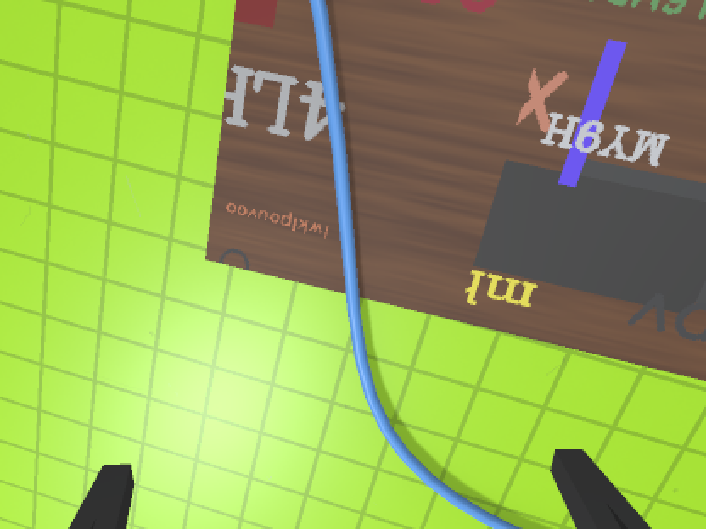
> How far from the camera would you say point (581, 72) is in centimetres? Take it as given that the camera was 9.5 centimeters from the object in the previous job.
I'd say 15.9 centimeters.
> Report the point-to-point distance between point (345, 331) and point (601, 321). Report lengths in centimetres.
6.5 centimeters
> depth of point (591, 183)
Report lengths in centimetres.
Approximately 16.8 centimeters.
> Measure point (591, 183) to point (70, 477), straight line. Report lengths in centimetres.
Roughly 18.7 centimeters.
